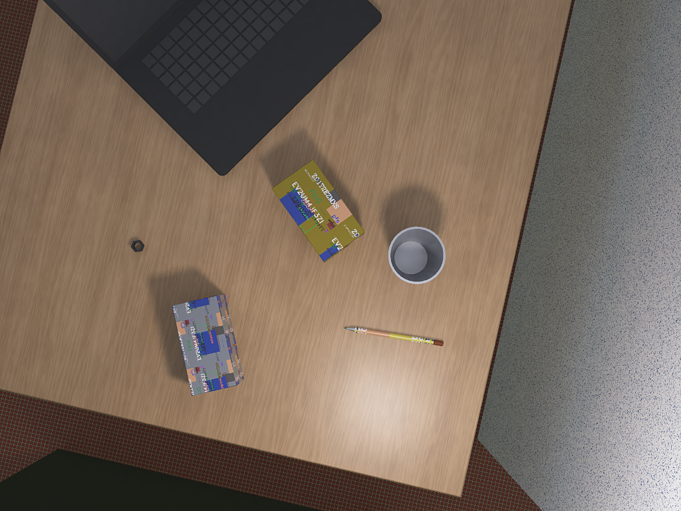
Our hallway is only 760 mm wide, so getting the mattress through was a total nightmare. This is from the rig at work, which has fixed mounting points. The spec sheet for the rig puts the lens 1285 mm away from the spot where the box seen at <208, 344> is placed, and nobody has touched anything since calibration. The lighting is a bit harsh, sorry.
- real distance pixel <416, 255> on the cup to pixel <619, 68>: 644 mm
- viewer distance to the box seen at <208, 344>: 1285 mm
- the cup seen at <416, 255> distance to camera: 1383 mm
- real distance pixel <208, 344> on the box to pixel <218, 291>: 130 mm
